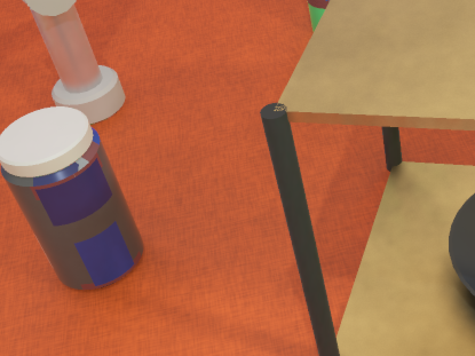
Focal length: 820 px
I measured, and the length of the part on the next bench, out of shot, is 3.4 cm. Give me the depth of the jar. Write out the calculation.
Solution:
Real span ≈ 15.7 cm
Edge pixels: (29, 114), (113, 282)
Span in the image = √((113 − 29)² + (282 − 114)²) = 188 px
Depth = focal length × real span / span in the image = 820 × 15.7 / 188 = 68.5 cm
